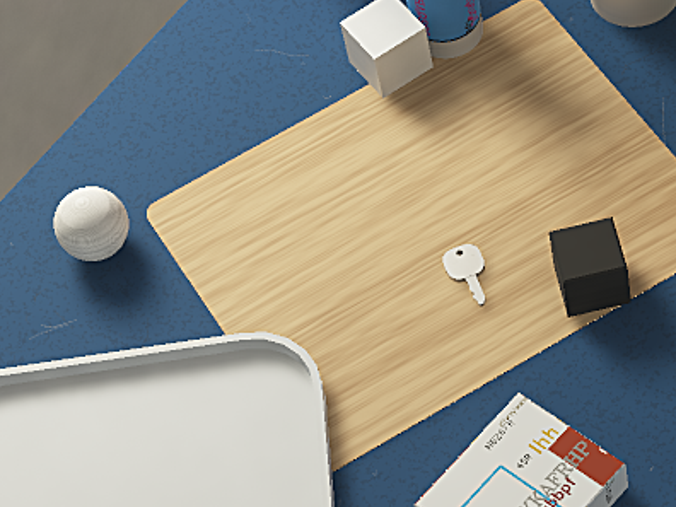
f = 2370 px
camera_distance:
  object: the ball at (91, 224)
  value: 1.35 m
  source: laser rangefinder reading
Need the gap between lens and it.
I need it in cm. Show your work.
Distance = 135.0 cm, as given
There's nothing to calculate: the depth is 135.0 cm.
